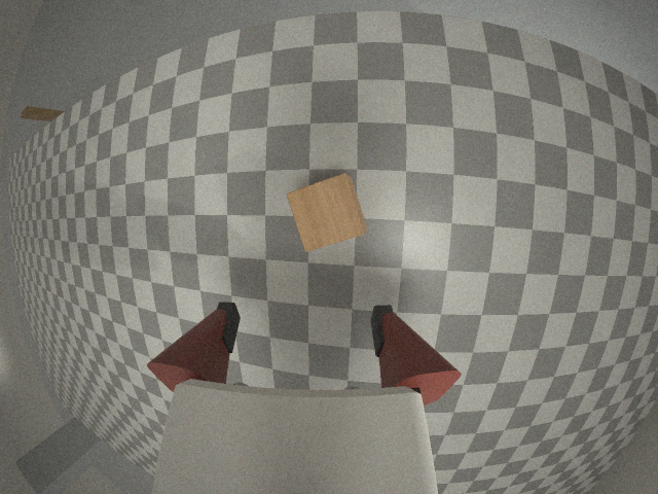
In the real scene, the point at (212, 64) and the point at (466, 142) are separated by 20.4 centimetres, point to point.
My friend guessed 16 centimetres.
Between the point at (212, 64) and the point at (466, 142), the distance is 20.4 centimetres.
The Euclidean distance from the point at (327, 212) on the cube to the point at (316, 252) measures 4.7 centimetres.
